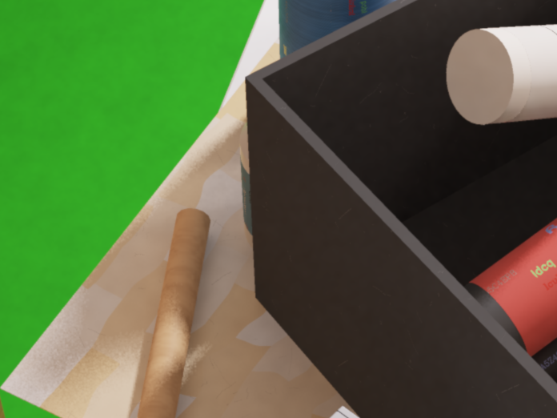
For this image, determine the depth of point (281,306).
121 centimetres
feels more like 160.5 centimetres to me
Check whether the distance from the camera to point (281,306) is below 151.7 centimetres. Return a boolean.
true
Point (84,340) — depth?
122.6 centimetres
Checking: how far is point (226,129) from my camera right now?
135 centimetres
